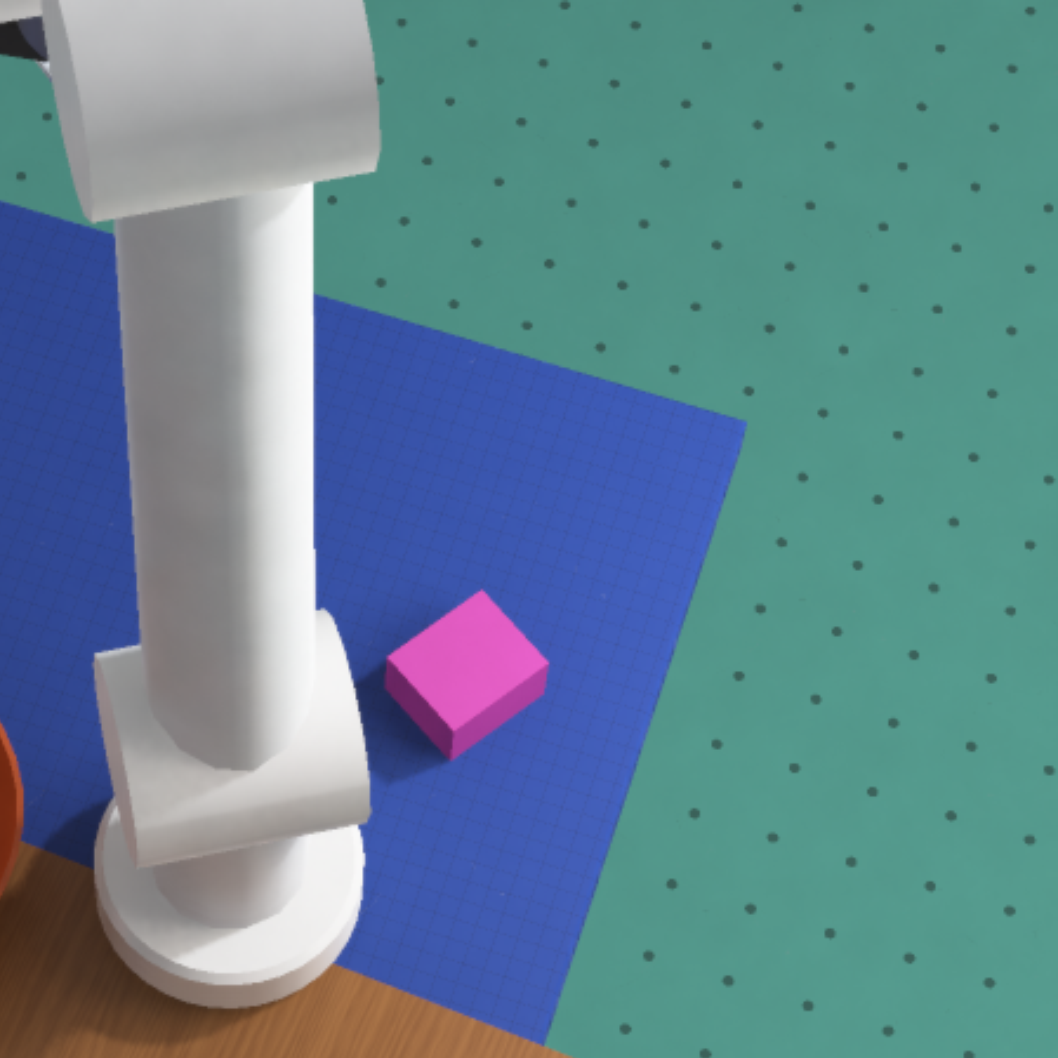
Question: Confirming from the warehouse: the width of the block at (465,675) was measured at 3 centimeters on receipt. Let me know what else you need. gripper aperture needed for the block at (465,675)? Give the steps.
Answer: Real size = 3.0 cm (given)
There's nothing to calculate: the width is 3.0 cm.
